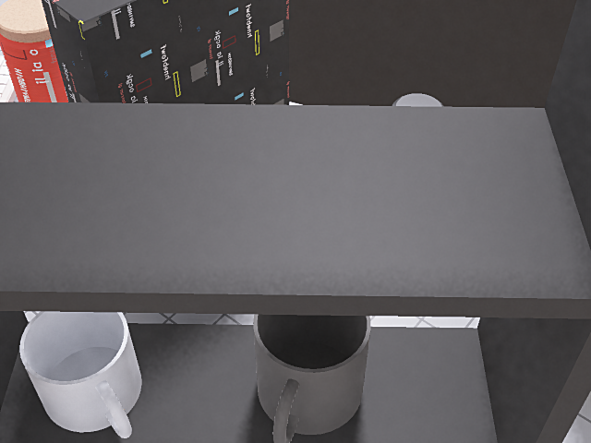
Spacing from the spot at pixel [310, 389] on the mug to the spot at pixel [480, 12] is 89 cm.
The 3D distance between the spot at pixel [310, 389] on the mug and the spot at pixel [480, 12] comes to 89 cm.
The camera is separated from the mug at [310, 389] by 70 cm.
